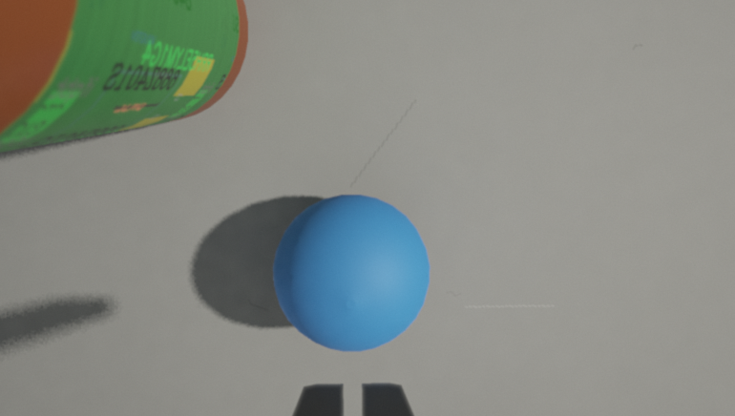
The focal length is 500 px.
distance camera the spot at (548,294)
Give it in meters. 0.207 m.
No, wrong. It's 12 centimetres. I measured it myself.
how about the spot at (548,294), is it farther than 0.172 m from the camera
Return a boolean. False
